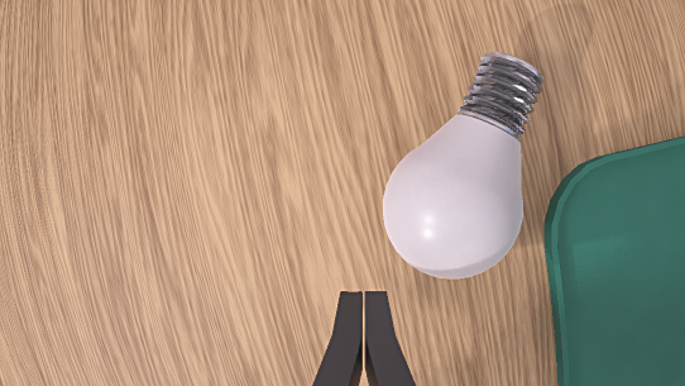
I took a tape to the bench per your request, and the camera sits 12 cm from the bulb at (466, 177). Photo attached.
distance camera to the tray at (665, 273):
15 cm
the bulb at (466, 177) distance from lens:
12 cm
